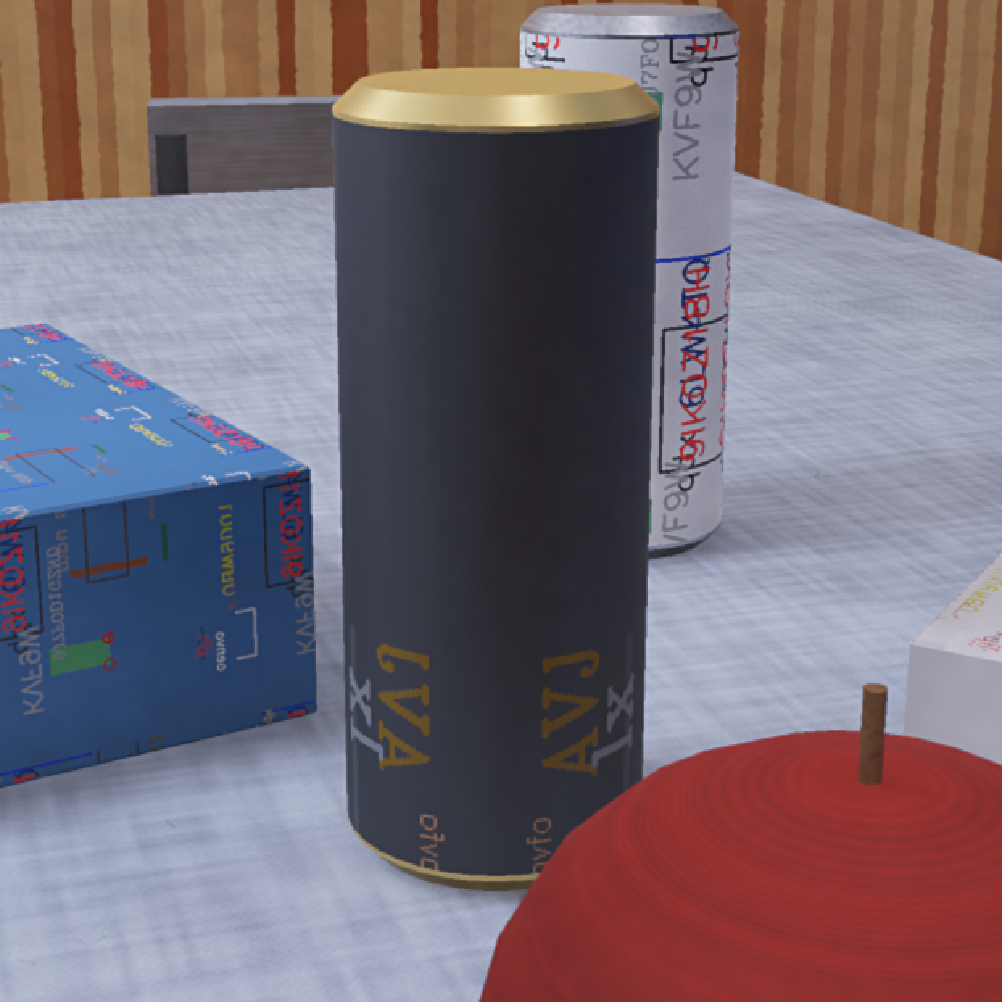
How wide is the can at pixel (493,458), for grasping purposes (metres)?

~0.051 m

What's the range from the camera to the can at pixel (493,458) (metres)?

~0.312 m

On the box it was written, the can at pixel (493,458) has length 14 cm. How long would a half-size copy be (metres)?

0.07 m

